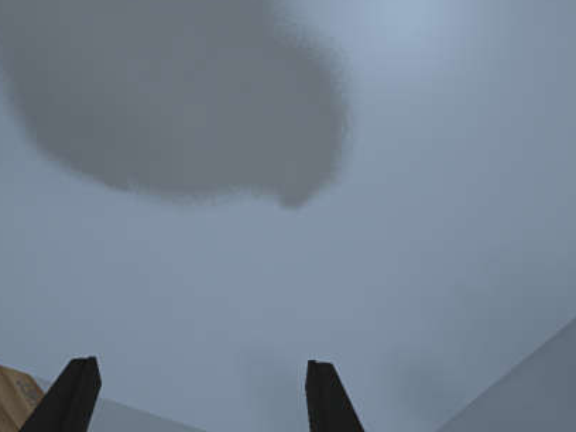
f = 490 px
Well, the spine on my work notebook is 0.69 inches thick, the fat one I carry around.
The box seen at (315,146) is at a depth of 6 inches.
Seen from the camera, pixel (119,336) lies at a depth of 8 inches.
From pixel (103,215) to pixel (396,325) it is 5 inches.
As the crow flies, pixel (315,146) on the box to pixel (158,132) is 2 inches.
